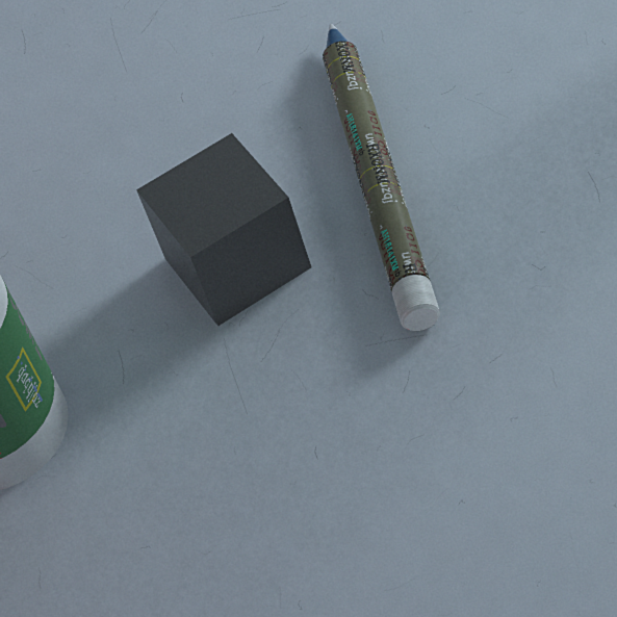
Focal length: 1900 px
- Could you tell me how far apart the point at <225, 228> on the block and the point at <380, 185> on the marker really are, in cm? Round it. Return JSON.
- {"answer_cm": 6}
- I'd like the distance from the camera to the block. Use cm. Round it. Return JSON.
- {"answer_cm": 60}
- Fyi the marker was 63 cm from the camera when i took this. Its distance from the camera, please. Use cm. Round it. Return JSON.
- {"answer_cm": 63}
